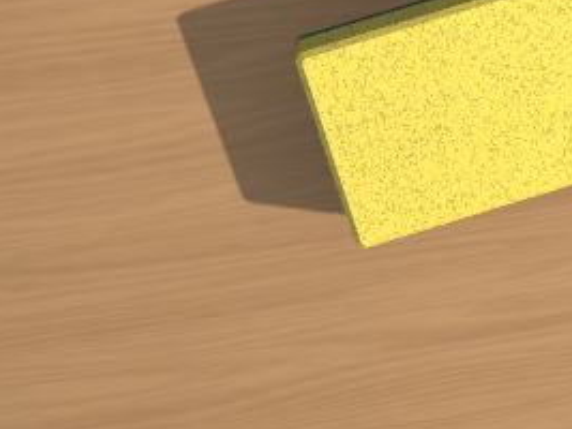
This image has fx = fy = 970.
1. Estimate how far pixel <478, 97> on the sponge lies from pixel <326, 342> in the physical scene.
12 cm
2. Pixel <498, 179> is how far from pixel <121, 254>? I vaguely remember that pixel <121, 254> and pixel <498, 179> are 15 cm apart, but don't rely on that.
14 cm
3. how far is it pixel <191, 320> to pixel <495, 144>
14 cm
